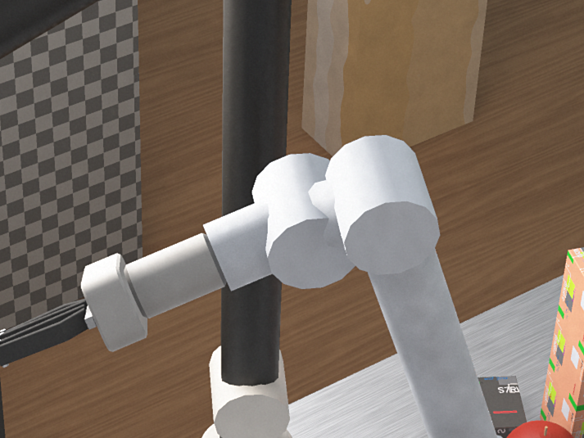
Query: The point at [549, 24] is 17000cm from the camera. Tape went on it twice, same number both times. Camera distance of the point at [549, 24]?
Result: 17000cm can't be right. It looks like about 399cm.
